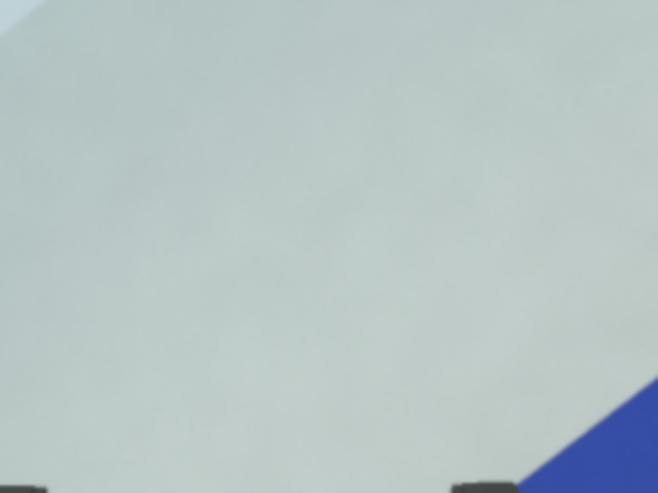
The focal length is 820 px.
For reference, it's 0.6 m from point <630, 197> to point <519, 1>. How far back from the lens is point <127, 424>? About 1.32 m.
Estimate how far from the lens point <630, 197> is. About 1.13 m.
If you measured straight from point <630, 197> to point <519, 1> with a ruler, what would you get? 0.6 m.
